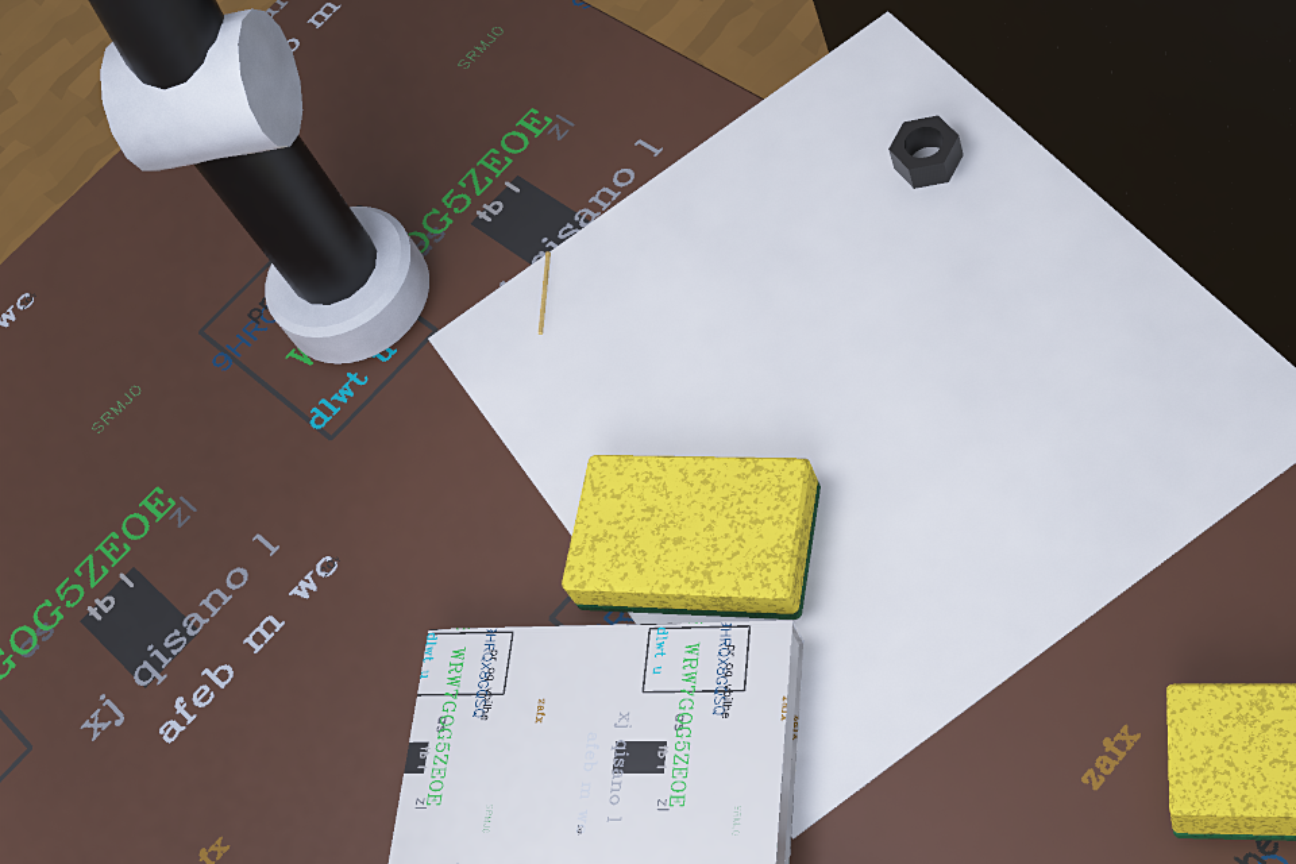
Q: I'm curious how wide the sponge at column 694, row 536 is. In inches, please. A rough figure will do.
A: about 3 in
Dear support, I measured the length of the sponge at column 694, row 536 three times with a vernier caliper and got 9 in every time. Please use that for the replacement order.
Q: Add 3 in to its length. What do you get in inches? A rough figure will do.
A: 12 in
